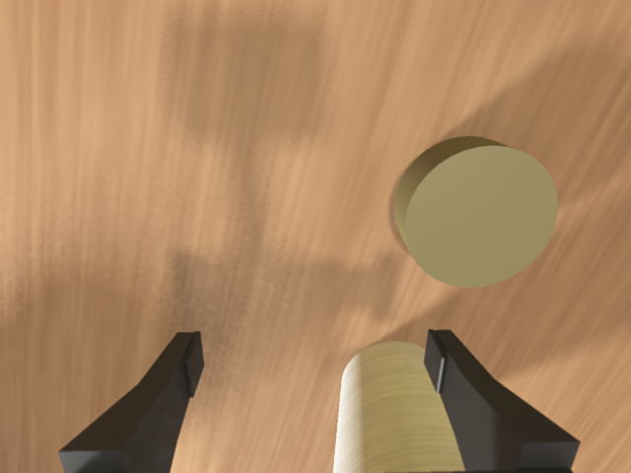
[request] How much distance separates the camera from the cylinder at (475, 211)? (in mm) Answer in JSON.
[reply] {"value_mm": 156}
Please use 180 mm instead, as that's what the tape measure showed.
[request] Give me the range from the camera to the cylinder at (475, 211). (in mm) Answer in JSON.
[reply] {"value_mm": 180}
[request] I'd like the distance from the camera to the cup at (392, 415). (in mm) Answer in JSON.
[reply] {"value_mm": 183}
